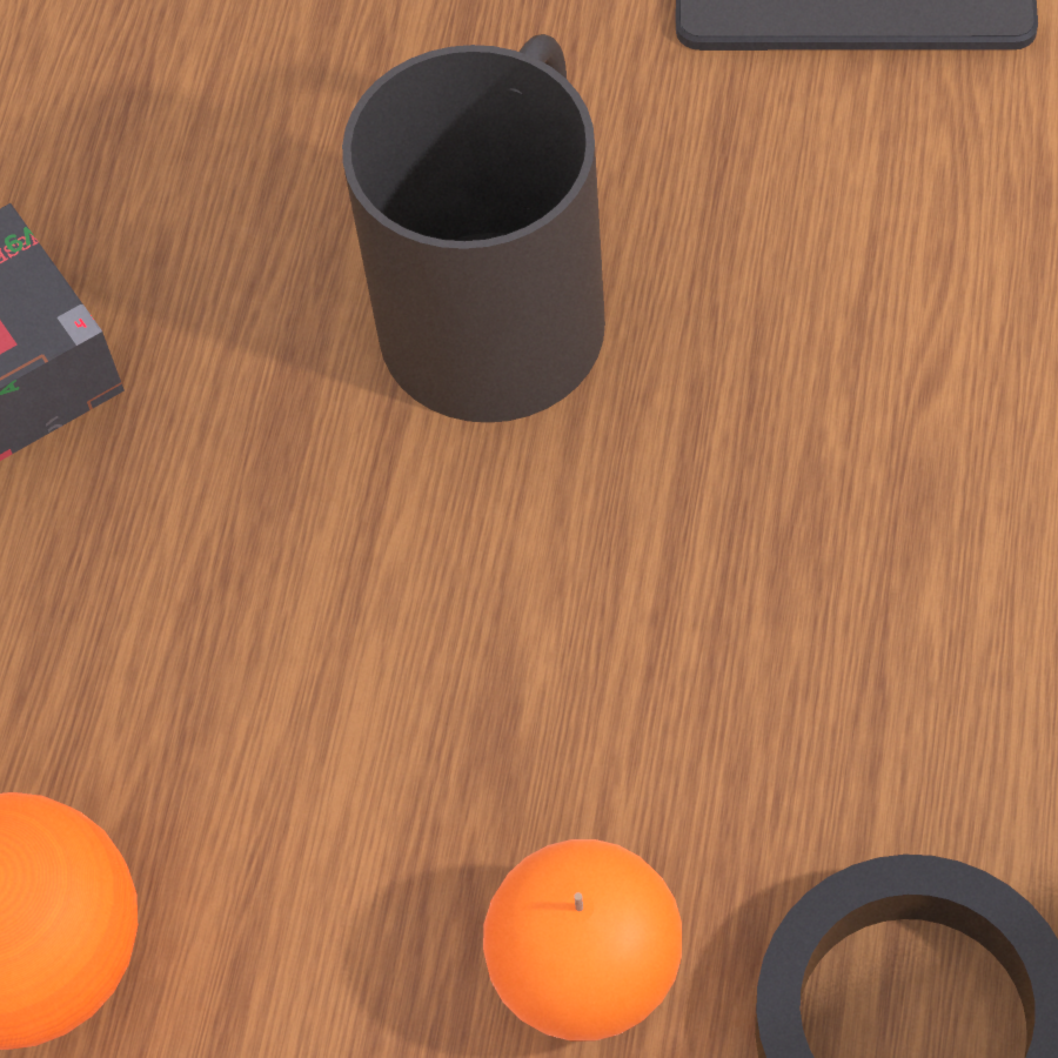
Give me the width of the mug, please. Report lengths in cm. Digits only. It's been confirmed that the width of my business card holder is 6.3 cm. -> 8.4
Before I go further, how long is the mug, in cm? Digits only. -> 14.1
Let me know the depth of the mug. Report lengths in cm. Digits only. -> 96.9
